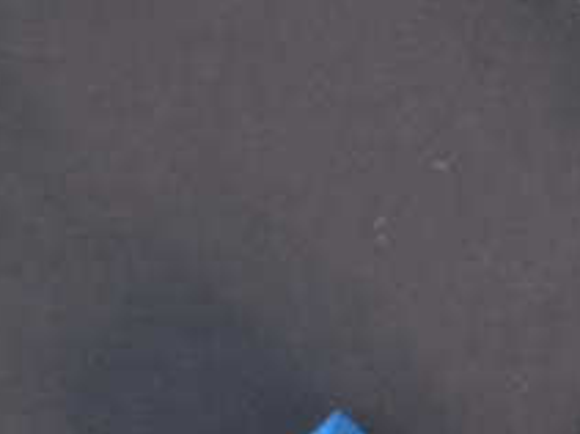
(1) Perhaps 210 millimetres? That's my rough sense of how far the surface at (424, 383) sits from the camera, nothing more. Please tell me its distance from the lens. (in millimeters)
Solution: 147
